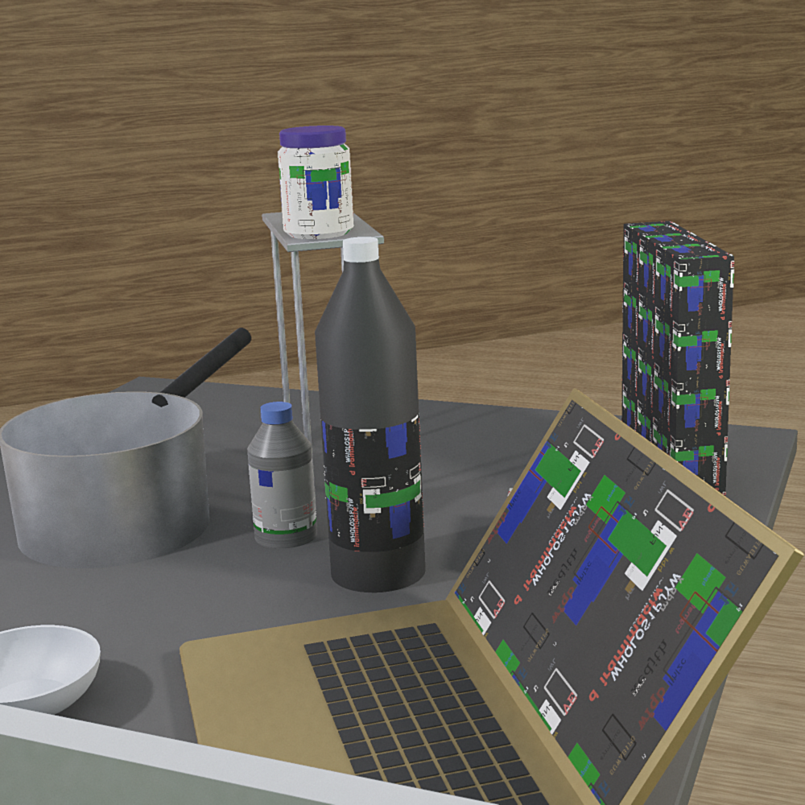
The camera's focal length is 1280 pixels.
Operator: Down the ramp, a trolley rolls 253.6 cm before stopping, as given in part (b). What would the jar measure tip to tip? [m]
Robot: Maybe 0.105m.
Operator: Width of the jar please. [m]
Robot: Around 0.067m across.
